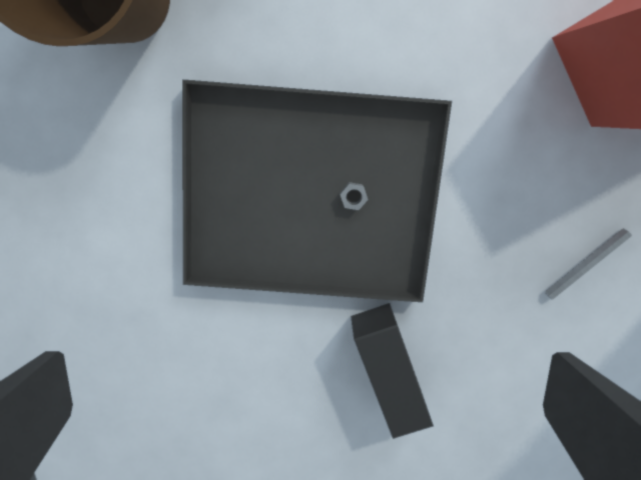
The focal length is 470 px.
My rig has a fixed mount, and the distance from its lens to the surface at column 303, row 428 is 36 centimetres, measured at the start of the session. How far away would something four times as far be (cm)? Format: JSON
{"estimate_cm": 144}
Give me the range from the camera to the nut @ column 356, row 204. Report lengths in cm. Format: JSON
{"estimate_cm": 30.2}
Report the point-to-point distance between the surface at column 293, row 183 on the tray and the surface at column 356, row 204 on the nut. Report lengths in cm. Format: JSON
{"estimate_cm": 4.3}
